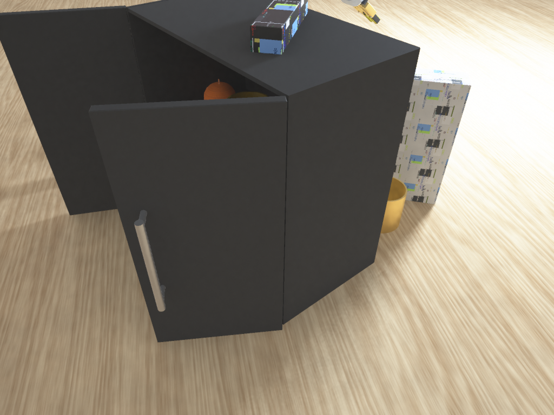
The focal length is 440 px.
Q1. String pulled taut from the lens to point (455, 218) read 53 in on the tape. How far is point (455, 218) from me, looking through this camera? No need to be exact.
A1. 53 in

